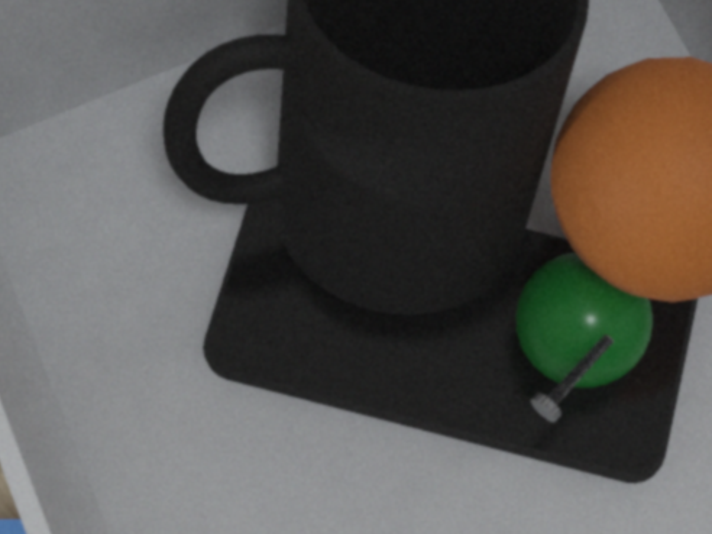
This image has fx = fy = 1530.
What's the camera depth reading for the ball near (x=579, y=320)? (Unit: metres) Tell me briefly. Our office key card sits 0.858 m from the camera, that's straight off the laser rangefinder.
Estimated at 0.463 m.

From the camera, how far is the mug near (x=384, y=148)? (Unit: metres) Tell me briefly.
About 0.425 m.

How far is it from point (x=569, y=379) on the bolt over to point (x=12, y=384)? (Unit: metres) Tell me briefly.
It's about 0.16 m.

